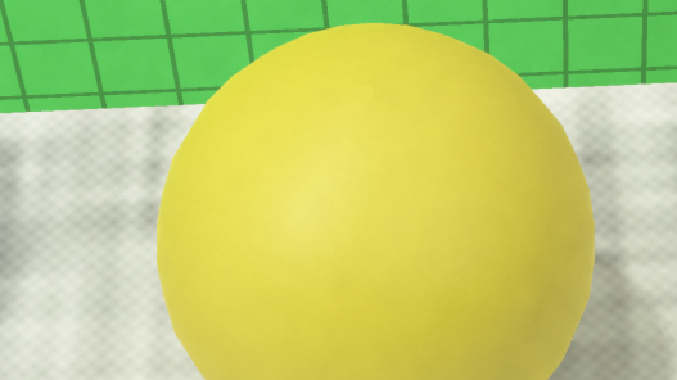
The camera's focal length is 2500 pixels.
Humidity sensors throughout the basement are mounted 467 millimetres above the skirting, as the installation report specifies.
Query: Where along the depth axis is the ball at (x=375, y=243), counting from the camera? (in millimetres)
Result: 296 millimetres.
